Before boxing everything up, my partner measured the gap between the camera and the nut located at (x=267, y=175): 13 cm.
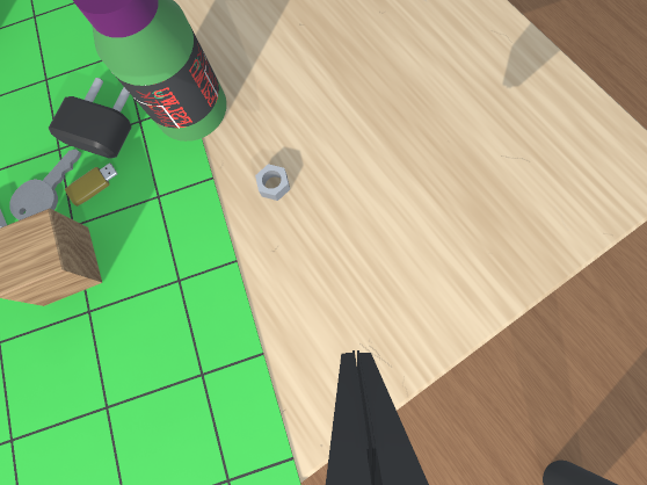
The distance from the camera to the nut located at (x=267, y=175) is 13 cm.
